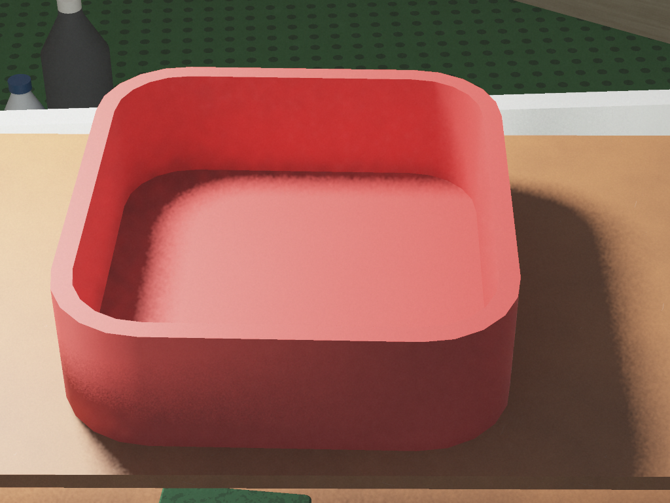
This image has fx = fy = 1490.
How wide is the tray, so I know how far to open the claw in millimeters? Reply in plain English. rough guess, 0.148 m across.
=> 153 mm or so.
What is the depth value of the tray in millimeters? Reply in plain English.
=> Its depth is about 573 mm.
